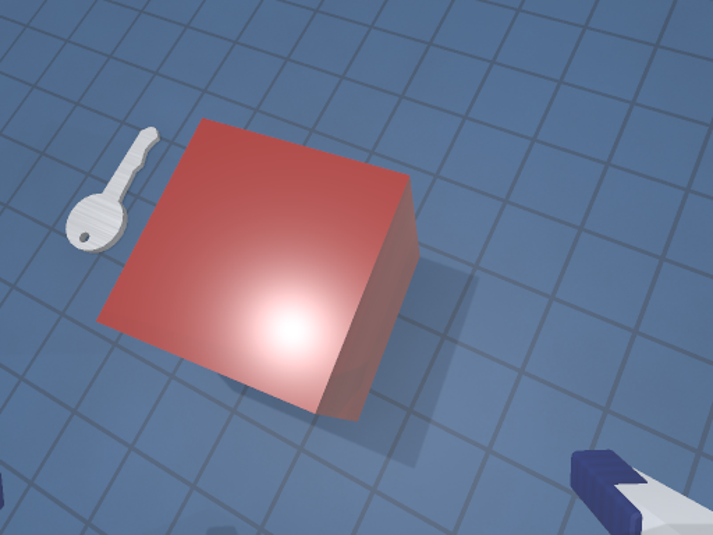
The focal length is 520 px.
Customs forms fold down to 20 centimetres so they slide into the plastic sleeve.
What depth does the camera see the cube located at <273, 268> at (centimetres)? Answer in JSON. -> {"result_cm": 11.5}
